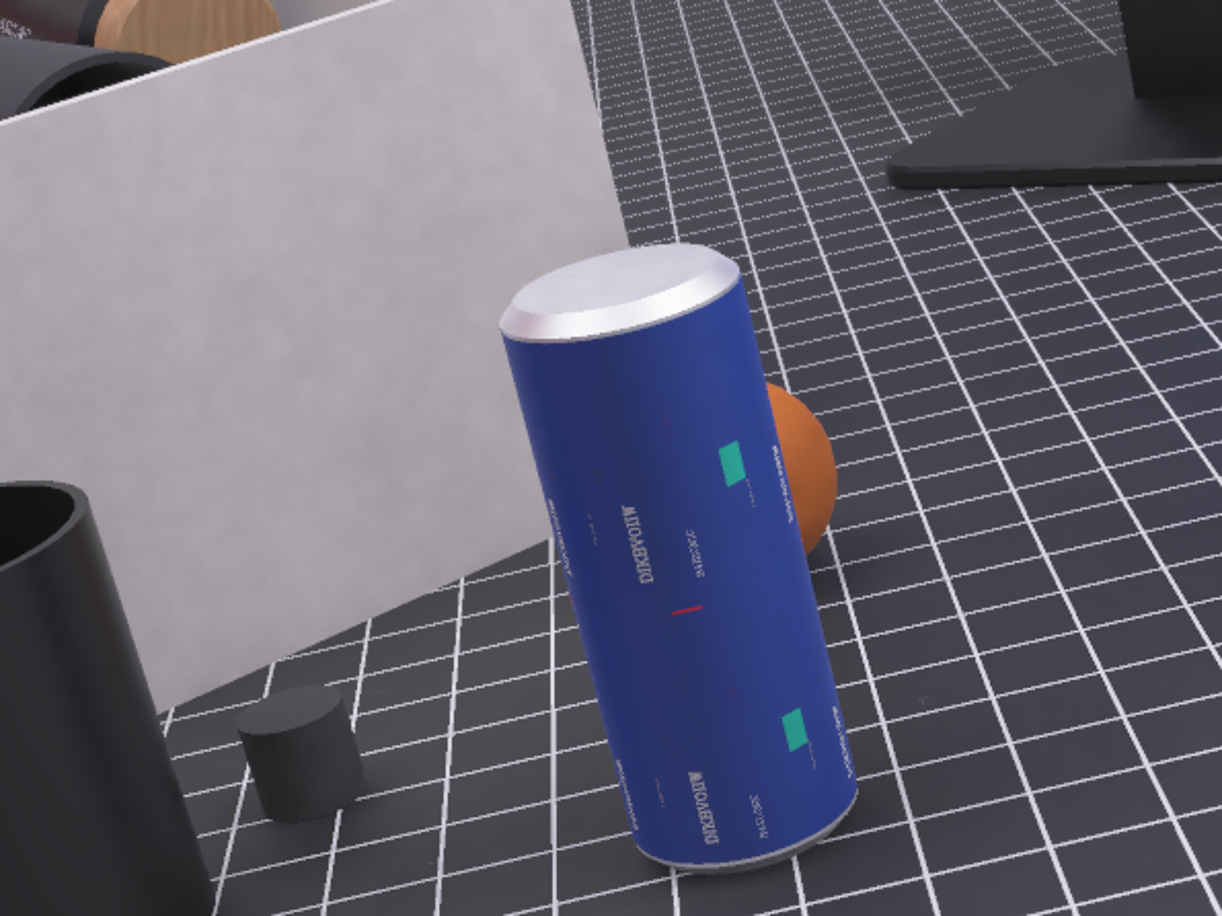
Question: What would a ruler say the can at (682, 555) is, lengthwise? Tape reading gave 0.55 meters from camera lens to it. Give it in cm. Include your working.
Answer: Depth ≈ 55.0 cm, as given
Endpoints: (608, 253), (761, 865)
Size in pixels = sqrt((761 - 608)^2 + (865 - 253)^2) = 631 px
Focal length ≈ 2800 px
True size = depth * size in pixels / focal length = 55.0 * 631 / 2800 = 12.4 cm
